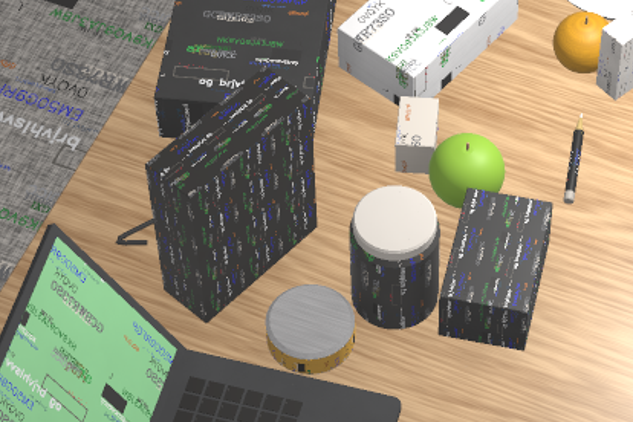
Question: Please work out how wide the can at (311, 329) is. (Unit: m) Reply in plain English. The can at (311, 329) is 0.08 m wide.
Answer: That's given as 0.08 m.

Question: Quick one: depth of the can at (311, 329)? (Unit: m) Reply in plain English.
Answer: That's 2.08 m.

